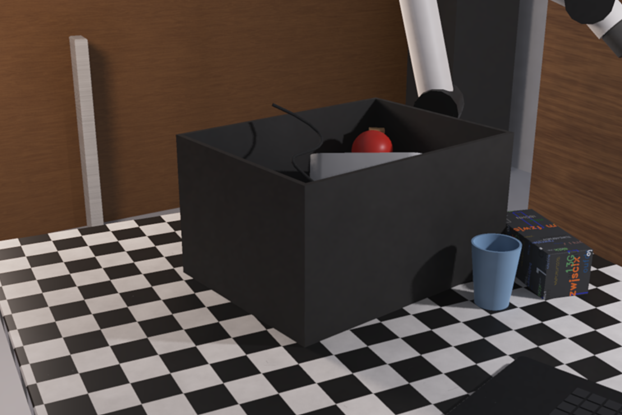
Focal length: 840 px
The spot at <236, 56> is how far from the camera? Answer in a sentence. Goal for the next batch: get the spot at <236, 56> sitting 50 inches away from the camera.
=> I'd estimate 154.7 inches.
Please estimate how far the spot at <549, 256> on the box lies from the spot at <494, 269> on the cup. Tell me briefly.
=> Looks like 3.7 inches.
